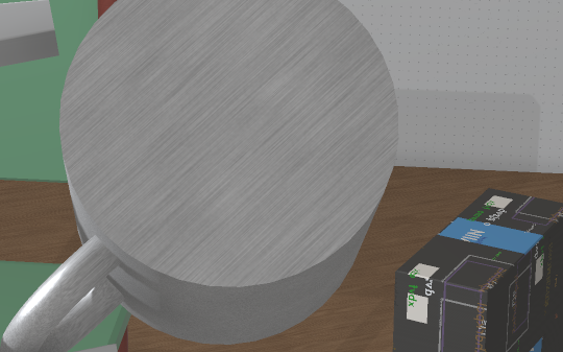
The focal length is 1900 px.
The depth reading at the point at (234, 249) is 456mm.
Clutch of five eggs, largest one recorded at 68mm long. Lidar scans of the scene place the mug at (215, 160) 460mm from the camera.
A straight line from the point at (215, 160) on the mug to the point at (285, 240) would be 26mm long.
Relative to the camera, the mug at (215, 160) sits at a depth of 460mm.
